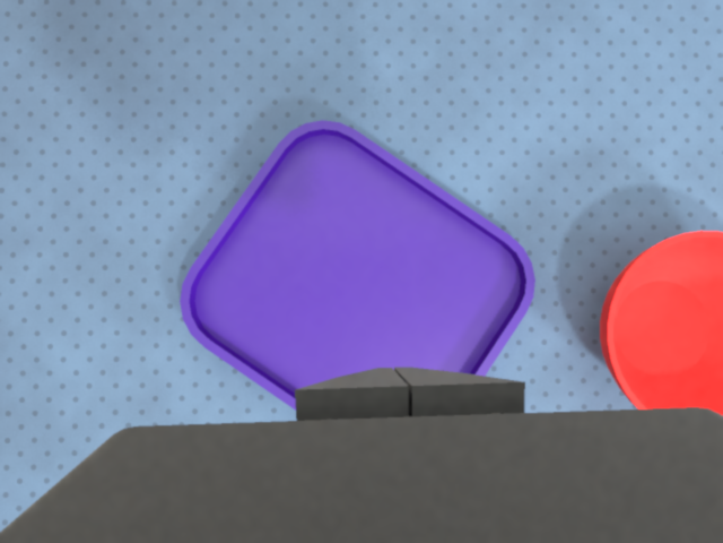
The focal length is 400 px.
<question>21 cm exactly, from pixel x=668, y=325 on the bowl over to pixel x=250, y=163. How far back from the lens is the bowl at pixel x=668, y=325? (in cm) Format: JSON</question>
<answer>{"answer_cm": 19}</answer>
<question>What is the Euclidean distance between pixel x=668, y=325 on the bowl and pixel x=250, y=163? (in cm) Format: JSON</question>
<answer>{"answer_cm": 21}</answer>
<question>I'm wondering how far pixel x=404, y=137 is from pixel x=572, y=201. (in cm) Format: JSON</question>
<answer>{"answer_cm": 9}</answer>
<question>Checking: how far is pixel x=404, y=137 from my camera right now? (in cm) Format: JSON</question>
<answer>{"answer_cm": 19}</answer>
